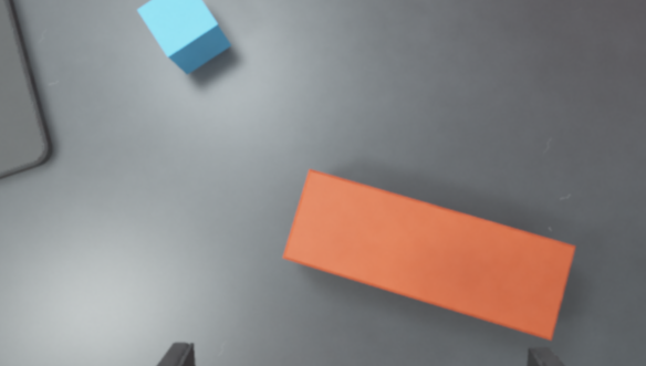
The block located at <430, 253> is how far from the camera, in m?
About 0.258 metres.
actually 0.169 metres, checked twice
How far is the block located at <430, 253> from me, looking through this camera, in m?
Using the given value, 0.169 metres.
